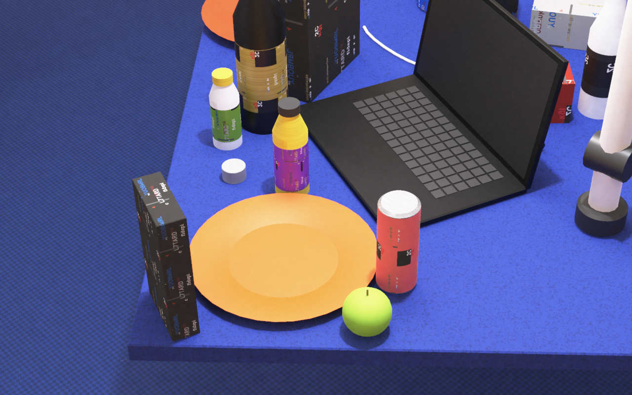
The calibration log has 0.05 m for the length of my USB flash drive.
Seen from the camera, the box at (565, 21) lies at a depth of 1.83 m.
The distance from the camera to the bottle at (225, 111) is 1.6 m.
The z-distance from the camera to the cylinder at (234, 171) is 1.57 m.
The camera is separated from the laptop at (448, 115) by 1.69 m.
